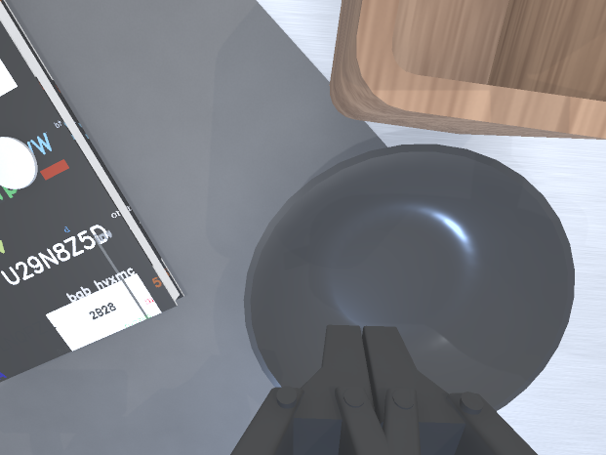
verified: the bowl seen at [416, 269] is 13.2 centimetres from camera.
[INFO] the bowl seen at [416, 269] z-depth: 13.2 centimetres
